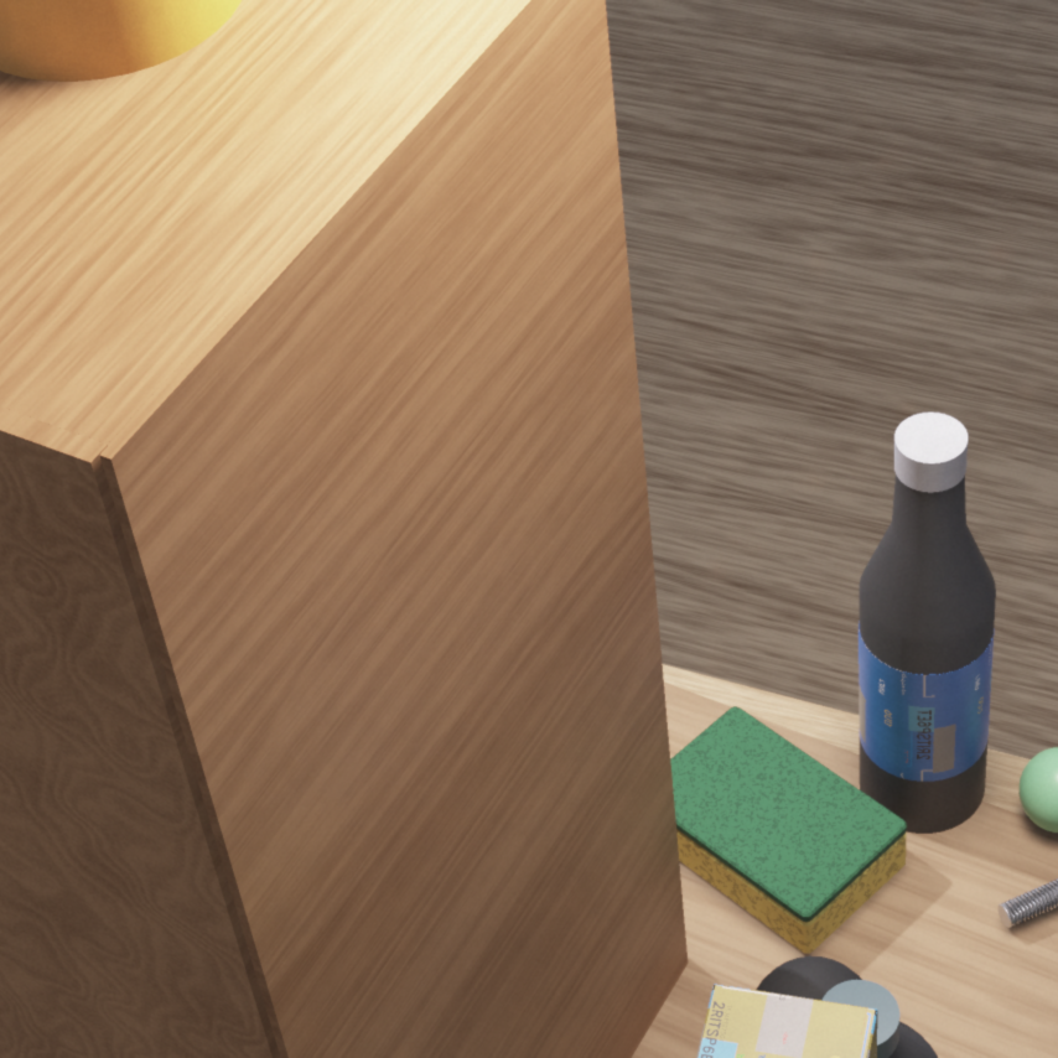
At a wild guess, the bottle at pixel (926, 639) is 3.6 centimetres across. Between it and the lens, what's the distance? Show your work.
Physical size ≈ 5.9 cm
Endpoints: (859, 623), (994, 623)
Apparent size = 994 - 859 = 135 px
Focal length ≈ 2560 px
Depth = focal length * physical size / apparent size = 2560 * 5.9 / 135 = 111.9 cm
